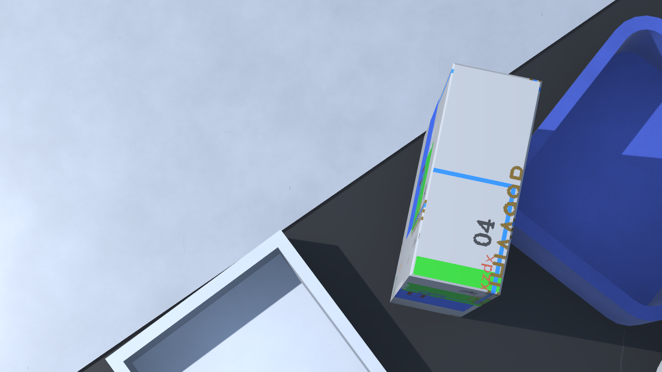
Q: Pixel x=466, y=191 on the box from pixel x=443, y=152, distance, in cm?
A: about 1.8 cm
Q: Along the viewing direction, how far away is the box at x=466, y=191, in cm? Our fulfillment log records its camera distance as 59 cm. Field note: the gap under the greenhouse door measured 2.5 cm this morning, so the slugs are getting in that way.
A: 59 cm
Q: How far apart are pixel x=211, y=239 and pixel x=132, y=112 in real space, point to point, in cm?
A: about 14.5 cm
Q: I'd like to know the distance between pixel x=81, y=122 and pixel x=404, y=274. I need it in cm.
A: about 83.7 cm
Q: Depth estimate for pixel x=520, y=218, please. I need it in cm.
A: about 71.4 cm
